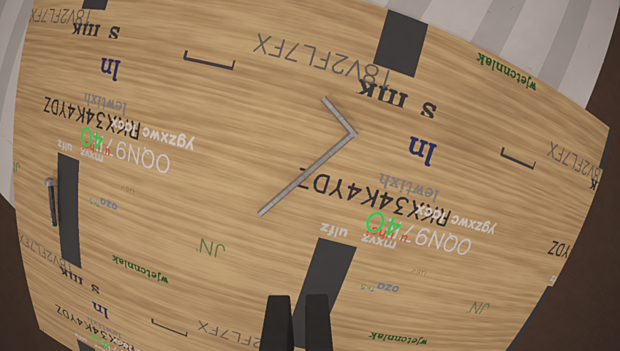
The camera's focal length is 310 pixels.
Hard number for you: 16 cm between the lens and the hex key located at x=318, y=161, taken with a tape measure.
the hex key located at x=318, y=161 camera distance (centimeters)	16
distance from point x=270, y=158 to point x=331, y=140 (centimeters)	3
